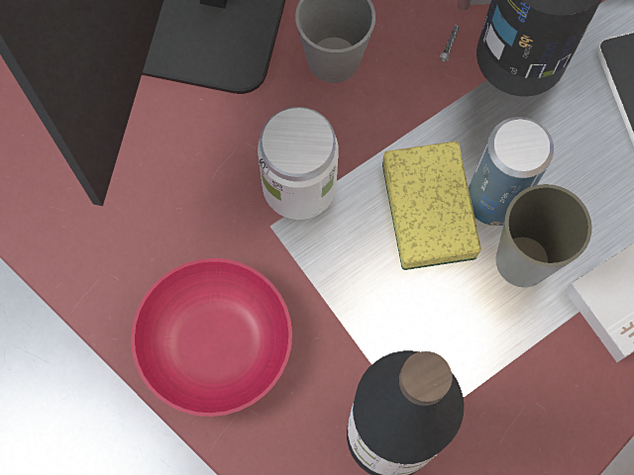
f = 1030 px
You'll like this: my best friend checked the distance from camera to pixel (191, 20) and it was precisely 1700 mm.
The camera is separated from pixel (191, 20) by 1700 mm.
